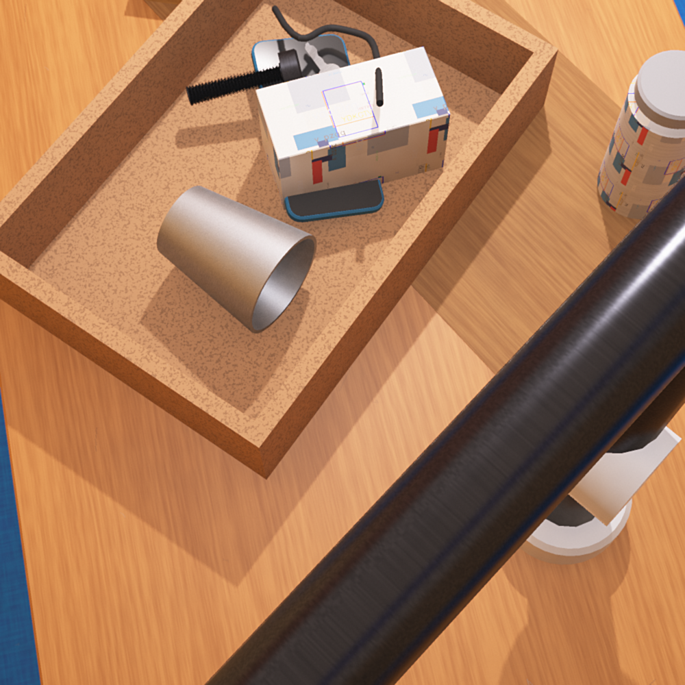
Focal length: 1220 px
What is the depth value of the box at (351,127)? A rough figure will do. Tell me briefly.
Maybe 89 cm.
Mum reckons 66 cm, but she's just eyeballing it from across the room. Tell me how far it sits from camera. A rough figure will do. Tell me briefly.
Roughly 89 cm from the viewpoint.
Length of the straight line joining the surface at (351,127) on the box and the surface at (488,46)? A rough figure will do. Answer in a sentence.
My estimate is 14 cm.
